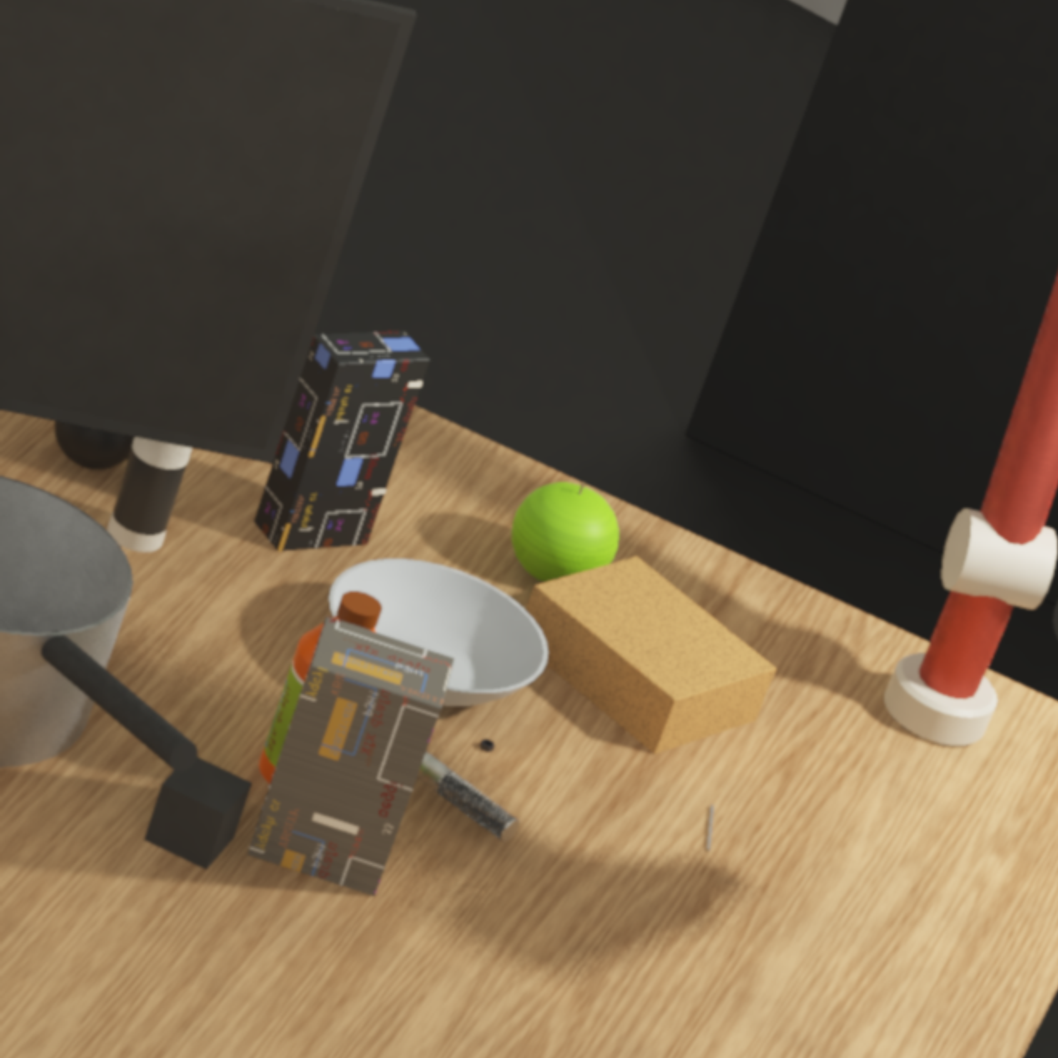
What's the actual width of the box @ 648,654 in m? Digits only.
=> 0.18
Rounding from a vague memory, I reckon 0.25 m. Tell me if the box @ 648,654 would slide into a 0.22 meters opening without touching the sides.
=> Yes.
